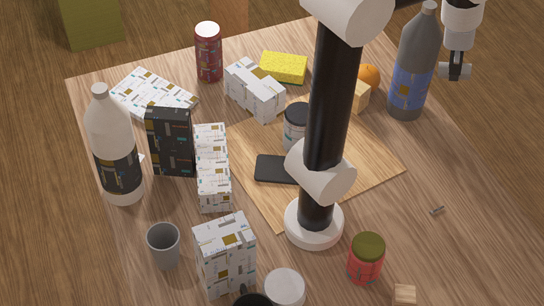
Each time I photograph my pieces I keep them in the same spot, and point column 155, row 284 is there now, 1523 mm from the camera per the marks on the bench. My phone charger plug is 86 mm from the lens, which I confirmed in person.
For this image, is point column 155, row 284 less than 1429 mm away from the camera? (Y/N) N.
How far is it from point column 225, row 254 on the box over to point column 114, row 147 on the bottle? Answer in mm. 352
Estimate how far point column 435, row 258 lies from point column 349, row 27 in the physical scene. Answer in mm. 730
